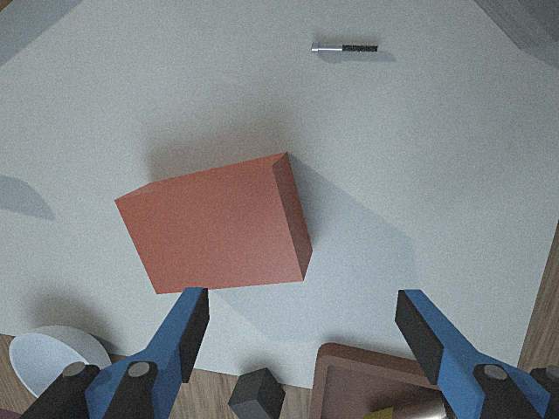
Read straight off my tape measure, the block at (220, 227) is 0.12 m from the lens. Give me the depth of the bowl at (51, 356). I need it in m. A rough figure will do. 0.21 m
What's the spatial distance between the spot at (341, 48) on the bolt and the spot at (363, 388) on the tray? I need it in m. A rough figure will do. 0.15 m
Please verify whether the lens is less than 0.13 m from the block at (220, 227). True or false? true
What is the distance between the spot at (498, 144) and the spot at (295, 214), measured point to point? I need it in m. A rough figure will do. 0.07 m
